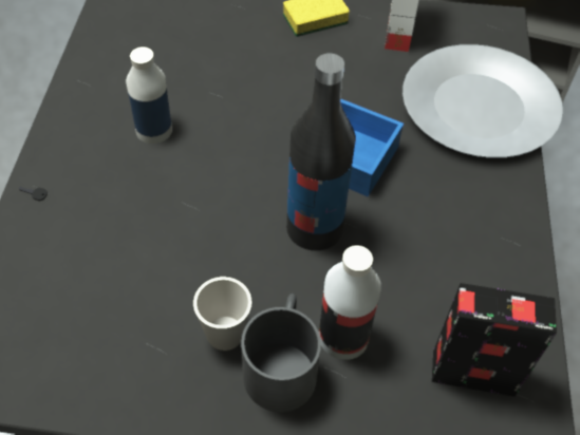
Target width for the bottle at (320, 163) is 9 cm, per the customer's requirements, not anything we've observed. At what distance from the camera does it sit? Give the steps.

Real span: about 7.3 cm
Edges: (289, 150), (353, 154)
Apparent span = sqrt((353 - 289)^2 + (154 - 150)^2) = 64 px
Focal length: about 760 px
Depth = focal length * real span / apparent span = 760 * 7.3 / 64 = 86.7 cm
